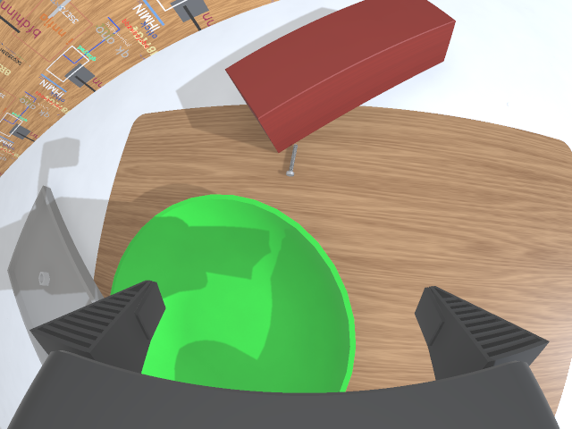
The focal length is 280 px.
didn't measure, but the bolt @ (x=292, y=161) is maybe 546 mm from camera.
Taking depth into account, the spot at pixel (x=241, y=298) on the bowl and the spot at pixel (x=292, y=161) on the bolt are 103 mm apart.
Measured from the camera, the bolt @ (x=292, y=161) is 196 mm away.
